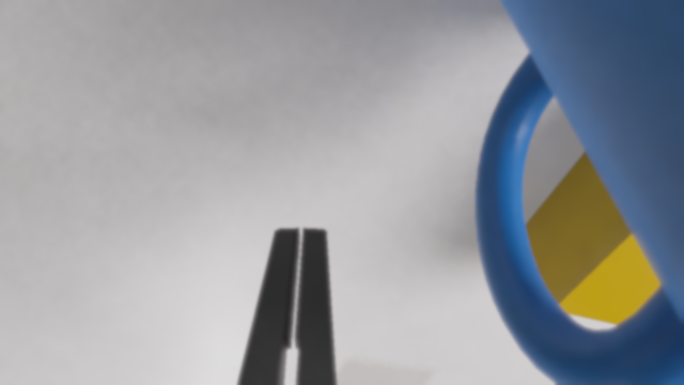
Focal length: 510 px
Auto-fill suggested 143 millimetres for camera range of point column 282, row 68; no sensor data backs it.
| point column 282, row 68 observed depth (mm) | 137 |
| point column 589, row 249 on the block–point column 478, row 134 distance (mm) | 45 |
